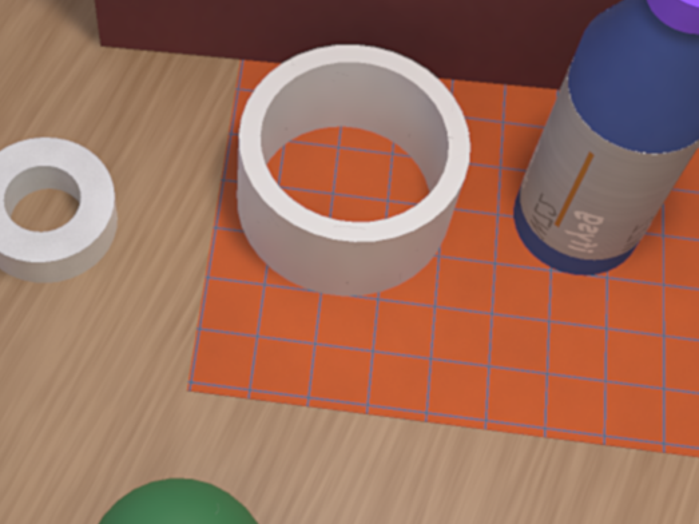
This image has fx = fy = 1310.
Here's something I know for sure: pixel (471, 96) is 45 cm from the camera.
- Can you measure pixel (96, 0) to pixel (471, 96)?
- 12.9 cm
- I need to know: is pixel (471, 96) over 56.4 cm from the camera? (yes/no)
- No
